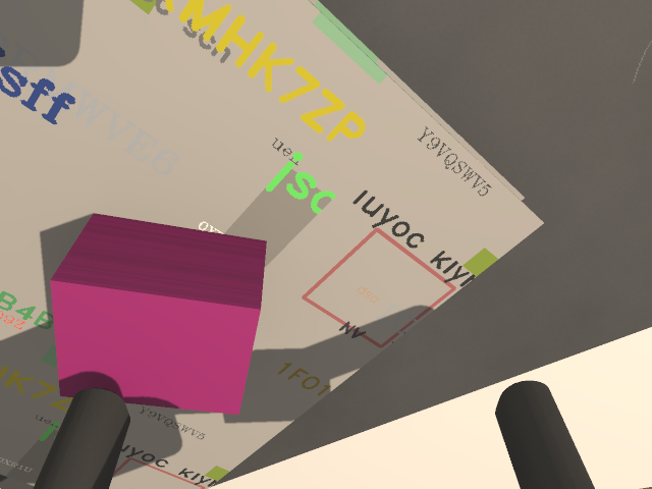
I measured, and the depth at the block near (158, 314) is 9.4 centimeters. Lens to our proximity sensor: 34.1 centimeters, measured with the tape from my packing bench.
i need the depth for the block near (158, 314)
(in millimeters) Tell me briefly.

Based on your figure, 94 millimetres.

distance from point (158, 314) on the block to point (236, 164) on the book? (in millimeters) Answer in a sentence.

It comes to 33 millimetres.

